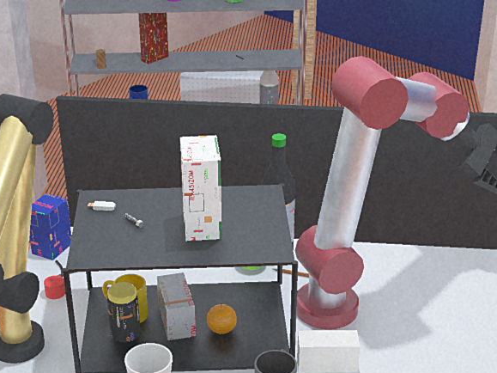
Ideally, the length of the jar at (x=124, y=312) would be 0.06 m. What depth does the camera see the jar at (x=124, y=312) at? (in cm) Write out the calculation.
True size ≈ 12.3 cm
Edges: (121, 282), (125, 342)
Size in the image = √((125 − 121)² + (342 − 282)²) = 60 px
Focal length ≈ 960 px
Distance from the camera = focal length × true size ÷ size in the image = 960 × 12.3 ÷ 60 = 196.8 cm
